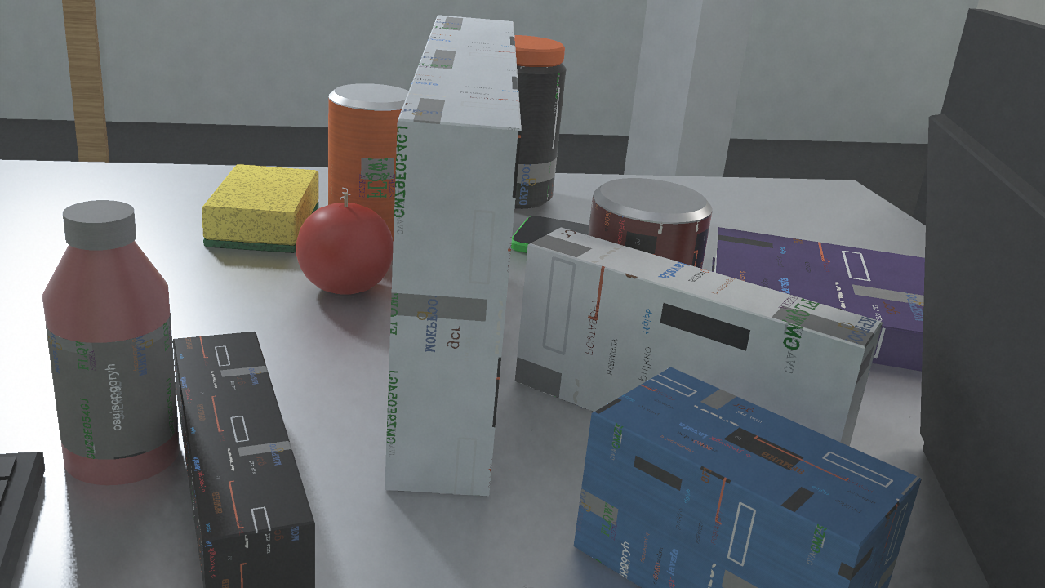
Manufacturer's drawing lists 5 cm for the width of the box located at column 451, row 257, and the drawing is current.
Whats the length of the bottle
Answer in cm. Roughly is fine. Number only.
13
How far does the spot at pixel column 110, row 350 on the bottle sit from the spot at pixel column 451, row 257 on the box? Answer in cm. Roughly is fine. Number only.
15
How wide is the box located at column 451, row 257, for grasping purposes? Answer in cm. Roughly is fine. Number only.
5
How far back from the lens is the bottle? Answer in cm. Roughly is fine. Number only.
42
